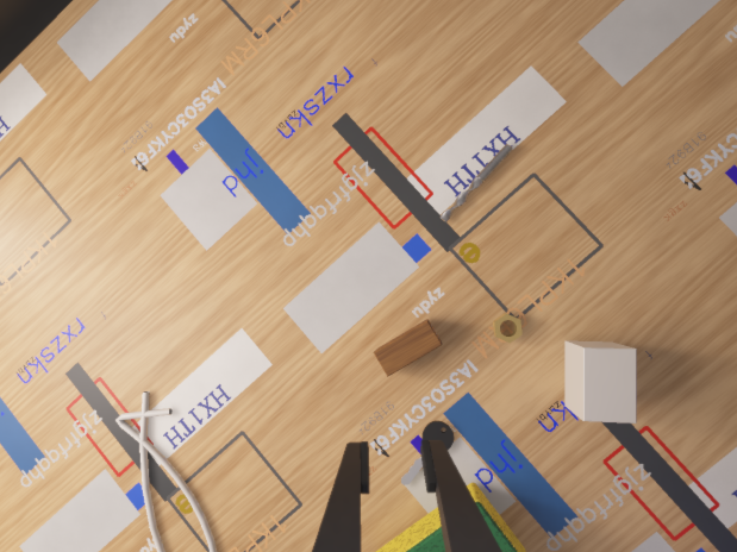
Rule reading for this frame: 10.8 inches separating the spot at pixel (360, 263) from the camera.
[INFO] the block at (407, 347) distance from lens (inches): 9.9
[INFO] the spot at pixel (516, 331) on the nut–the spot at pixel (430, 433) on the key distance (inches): 2.9
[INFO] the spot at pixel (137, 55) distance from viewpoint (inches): 11.6
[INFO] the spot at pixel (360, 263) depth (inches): 10.8
